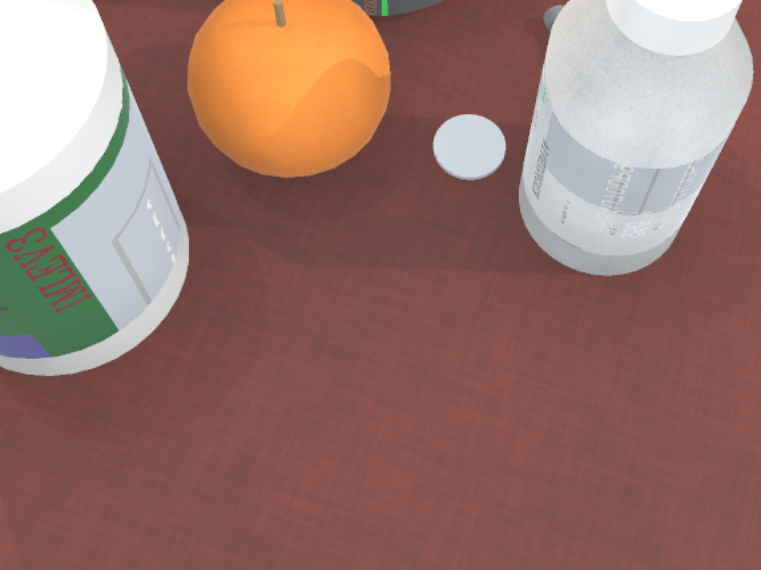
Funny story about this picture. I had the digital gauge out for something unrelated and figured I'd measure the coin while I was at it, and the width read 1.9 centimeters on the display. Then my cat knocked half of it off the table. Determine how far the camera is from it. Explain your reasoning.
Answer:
True size ~ 1.9 cm (from the question)
Edge pixels: (434, 146), (504, 146)
Apparent size = 504 - 434 = 70 px
Focal length ~ 1060 px
Distance from the camera = focal length * true size / apparent size = 1060 * 1.9 / 70 = 28.8 cm
